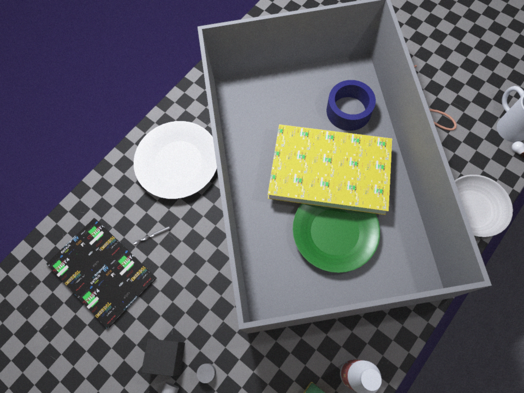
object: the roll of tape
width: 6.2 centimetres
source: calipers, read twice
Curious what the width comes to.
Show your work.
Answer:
Real size = 6.2 cm (from the question)
No estimate is needed, so the answer is 6.2 cm.
